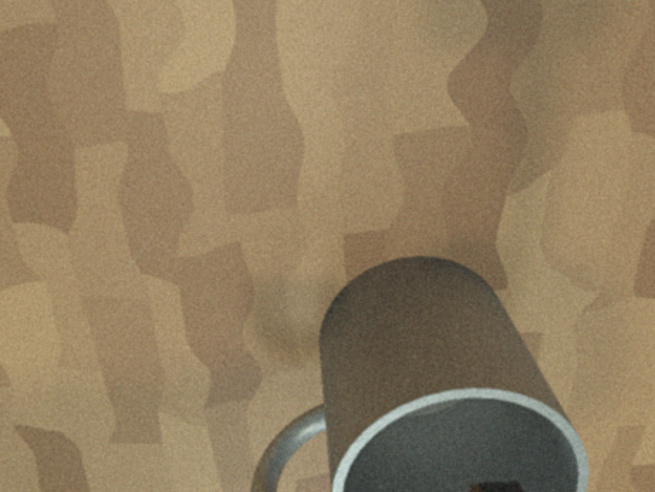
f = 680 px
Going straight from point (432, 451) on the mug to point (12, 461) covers 18.1 cm.
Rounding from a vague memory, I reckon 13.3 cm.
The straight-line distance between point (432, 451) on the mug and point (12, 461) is 18.1 cm.
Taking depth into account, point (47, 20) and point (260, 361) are 14.8 cm apart.
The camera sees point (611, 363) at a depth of 28.7 cm.
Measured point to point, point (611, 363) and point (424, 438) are 8.7 cm apart.
